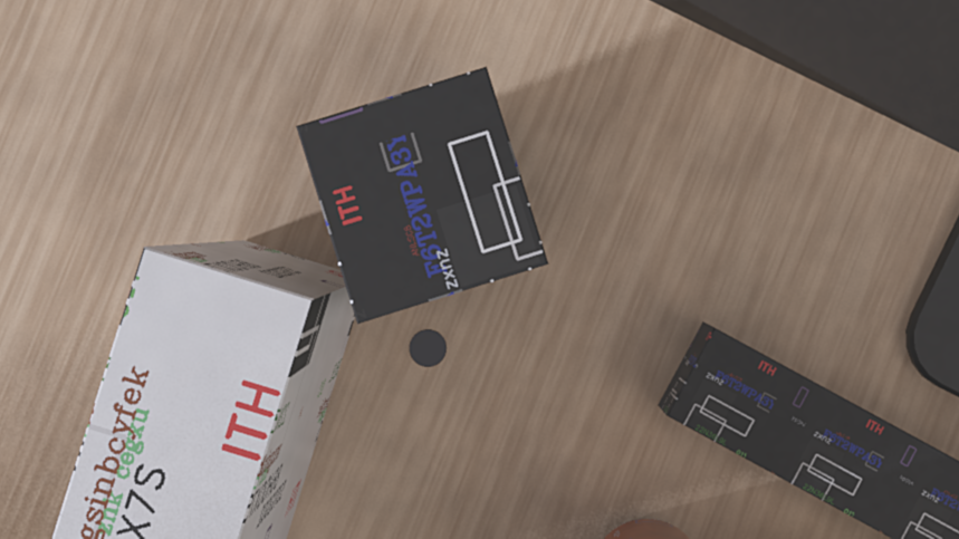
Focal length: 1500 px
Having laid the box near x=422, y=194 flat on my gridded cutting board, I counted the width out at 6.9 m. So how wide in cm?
6.9 m can't be right. It looks like about 6.9 centimeters.
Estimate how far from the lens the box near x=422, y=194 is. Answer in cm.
52.1 centimeters.
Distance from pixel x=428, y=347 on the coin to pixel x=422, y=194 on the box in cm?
21 centimeters.
